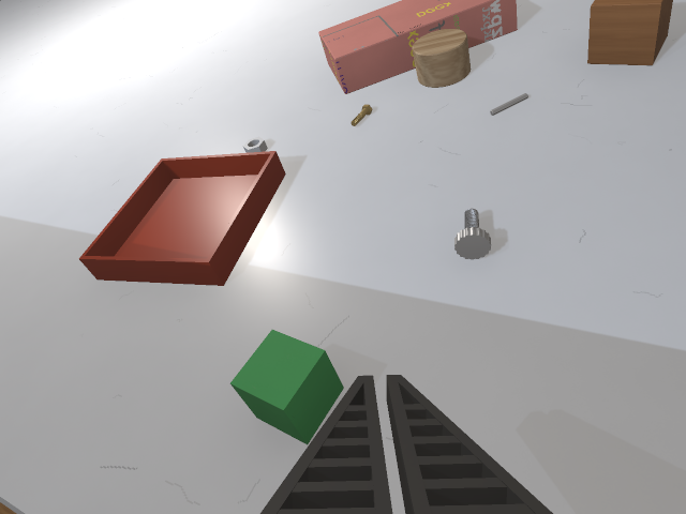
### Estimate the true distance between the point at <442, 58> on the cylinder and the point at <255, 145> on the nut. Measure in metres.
0.165 m.

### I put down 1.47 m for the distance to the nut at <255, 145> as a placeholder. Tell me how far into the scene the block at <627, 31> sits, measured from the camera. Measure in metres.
0.363 m.

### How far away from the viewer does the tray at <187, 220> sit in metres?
0.386 m.

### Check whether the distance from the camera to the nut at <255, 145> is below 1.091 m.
Yes.

